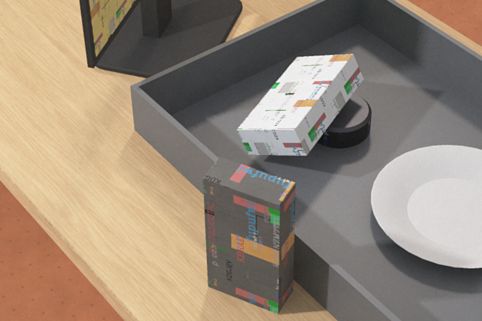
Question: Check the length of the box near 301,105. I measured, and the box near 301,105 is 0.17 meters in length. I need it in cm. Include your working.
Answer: Real size ≈ 17.0 cm (from the question)
Answer: 17.0 cm
